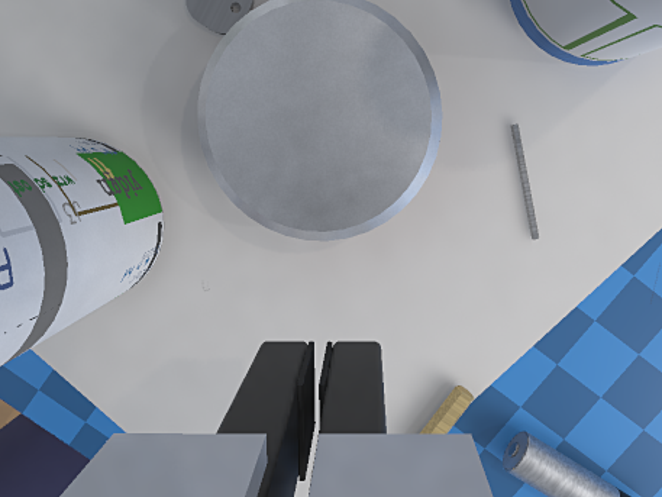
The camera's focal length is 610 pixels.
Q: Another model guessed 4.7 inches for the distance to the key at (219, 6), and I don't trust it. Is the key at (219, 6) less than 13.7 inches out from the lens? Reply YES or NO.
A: YES.
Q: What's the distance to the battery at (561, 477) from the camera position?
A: 9.6 inches from the camera.
